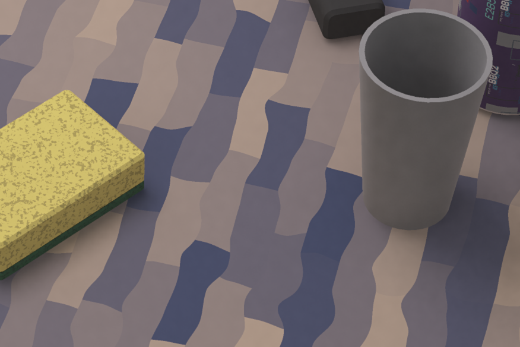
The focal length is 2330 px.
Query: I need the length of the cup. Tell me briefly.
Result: 0.4 ft, roughly.
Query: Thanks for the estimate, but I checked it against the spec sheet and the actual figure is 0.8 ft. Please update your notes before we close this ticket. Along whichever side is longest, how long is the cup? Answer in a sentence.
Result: No need to estimate: it's 0.8 ft.
